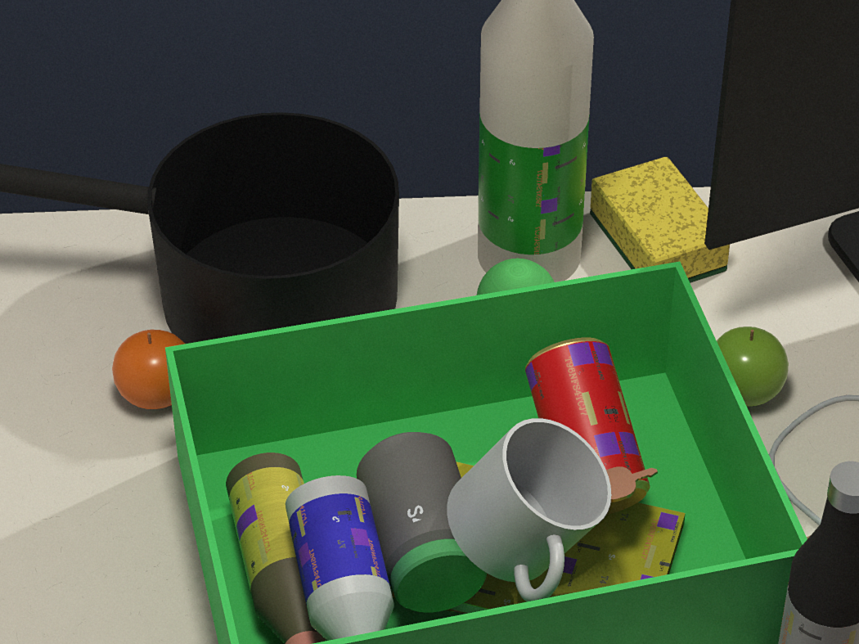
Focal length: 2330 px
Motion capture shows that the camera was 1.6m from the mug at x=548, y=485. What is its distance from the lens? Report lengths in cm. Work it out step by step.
Depth ≈ 160.0 cm (as stated)
Answer: 160.0 cm
